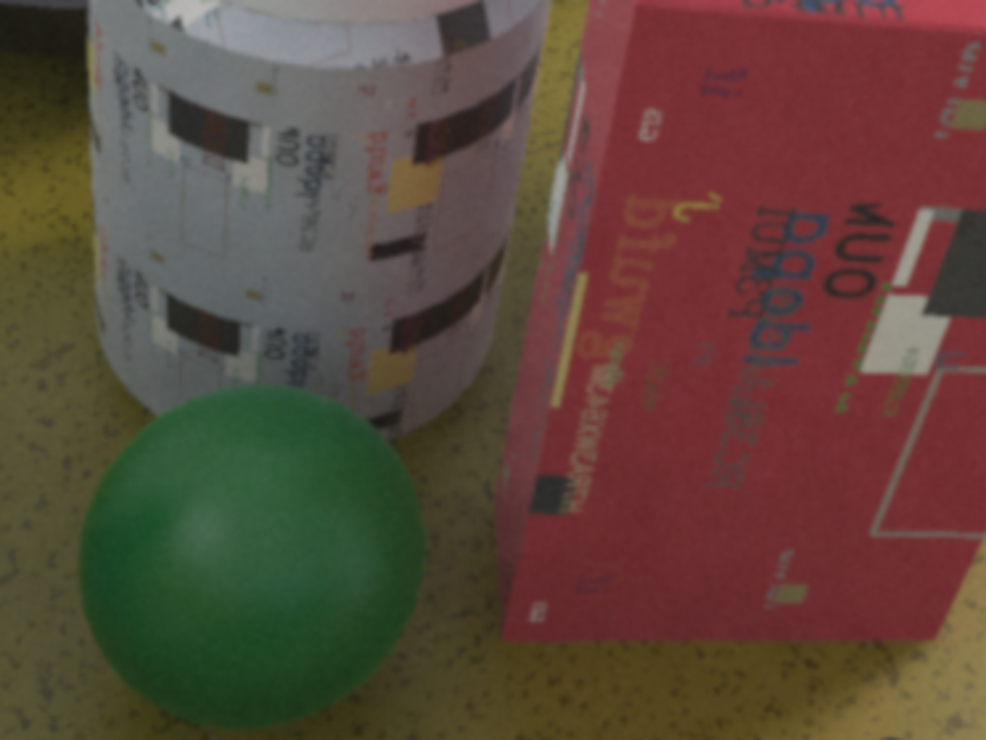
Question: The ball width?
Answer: about 5.7 cm

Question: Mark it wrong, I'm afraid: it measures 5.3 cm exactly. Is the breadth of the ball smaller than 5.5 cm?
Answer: yes

